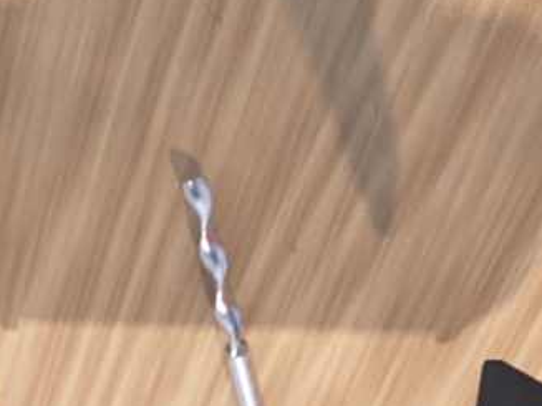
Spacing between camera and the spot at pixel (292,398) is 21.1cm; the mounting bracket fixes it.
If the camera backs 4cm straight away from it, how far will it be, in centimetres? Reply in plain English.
Going by the figure you gave, it's 25.1cm.

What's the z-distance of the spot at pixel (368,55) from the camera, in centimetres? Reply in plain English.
Measured from the camera, the spot at pixel (368,55) is 19.3cm away.

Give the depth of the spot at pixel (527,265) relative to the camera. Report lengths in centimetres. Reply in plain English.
The spot at pixel (527,265) is at a depth of 21cm.

